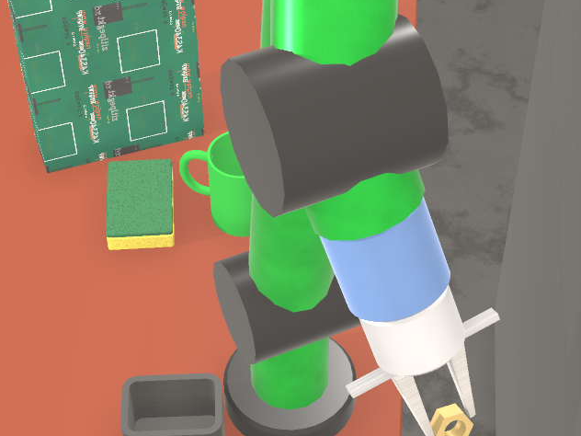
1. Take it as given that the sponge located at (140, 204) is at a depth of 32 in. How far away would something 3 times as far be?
96 in
